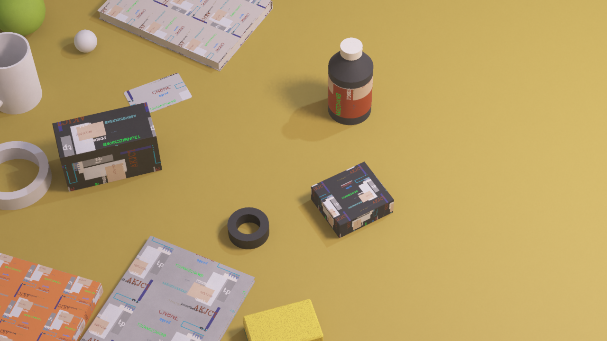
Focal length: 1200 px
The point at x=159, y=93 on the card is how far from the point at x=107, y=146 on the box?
approximately 18 cm
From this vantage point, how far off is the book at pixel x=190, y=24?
approximately 180 cm
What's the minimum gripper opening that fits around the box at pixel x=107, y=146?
approximately 13 cm
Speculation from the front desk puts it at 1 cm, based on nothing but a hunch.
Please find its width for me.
approximately 13 cm
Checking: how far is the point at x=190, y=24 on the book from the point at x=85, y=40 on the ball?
approximately 16 cm
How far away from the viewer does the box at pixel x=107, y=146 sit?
approximately 158 cm
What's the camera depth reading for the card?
approximately 174 cm
